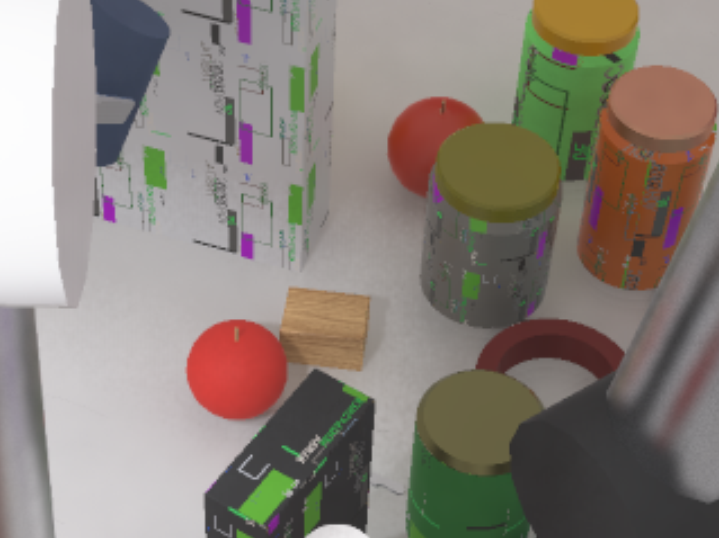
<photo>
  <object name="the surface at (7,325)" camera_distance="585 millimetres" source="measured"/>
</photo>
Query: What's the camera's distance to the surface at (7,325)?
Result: 585 millimetres.
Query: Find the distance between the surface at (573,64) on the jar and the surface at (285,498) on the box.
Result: 508 millimetres.
